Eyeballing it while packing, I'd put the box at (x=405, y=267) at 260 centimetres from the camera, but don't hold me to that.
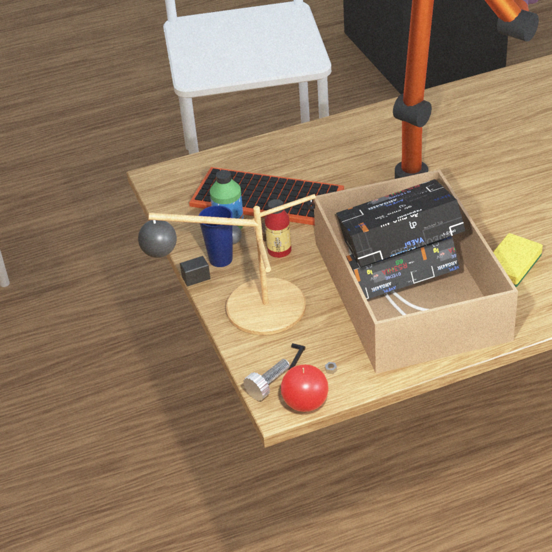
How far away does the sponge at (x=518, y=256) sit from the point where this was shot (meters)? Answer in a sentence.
Seen from the camera, the sponge at (x=518, y=256) lies at a depth of 2.26 m.
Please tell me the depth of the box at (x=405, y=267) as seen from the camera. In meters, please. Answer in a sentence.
The z-distance from the camera to the box at (x=405, y=267) is 2.18 m.
